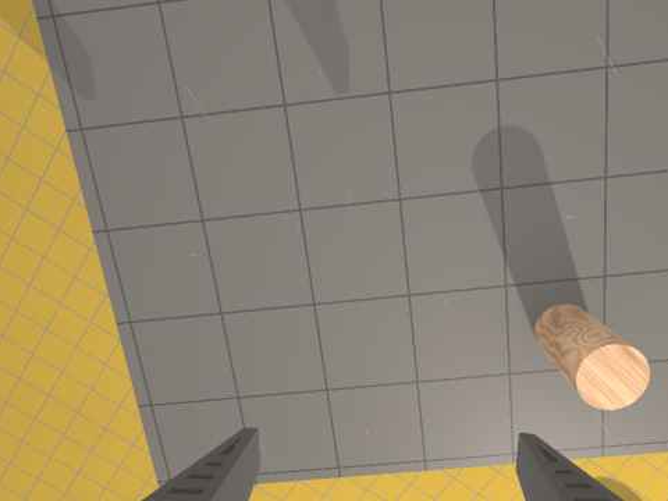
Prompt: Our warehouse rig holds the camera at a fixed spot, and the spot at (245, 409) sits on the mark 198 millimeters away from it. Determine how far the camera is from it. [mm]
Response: The answer is 198 millimeters.

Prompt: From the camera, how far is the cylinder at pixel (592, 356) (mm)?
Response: That's 130 millimeters.

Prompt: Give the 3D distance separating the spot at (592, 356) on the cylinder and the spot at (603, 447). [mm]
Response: I get 85 millimeters.

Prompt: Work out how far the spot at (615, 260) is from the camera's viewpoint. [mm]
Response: 161 millimeters from the camera.

